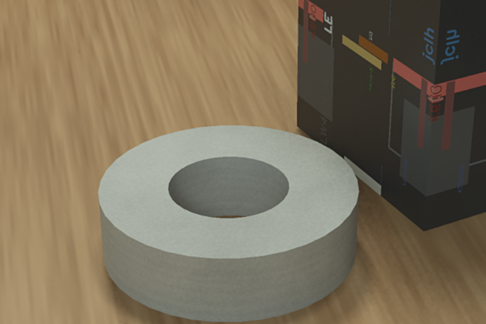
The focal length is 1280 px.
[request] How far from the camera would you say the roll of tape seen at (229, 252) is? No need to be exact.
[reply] Approx. 31 centimetres
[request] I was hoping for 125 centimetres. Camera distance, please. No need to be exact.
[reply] Approx. 31 centimetres
